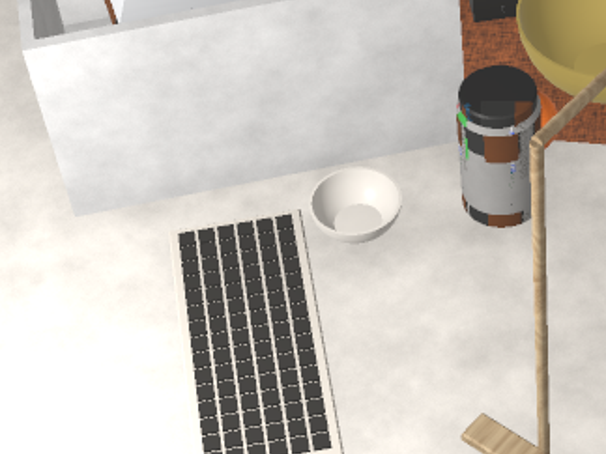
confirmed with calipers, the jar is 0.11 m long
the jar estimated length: 0.11 m.
